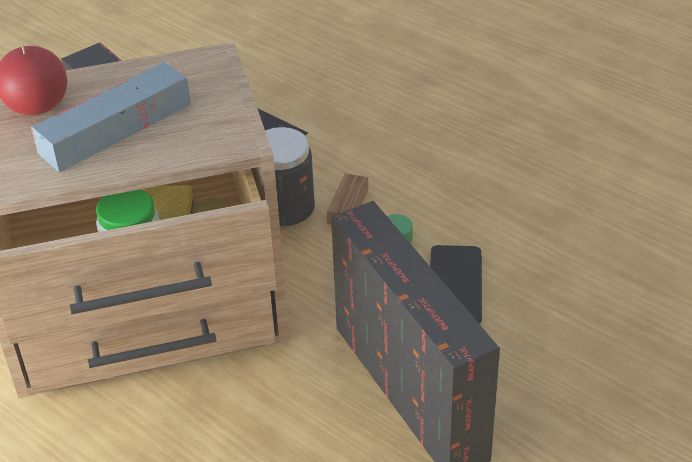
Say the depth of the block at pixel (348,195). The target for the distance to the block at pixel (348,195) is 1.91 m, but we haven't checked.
Approx. 1.74 m
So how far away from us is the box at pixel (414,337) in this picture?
Approx. 1.35 m
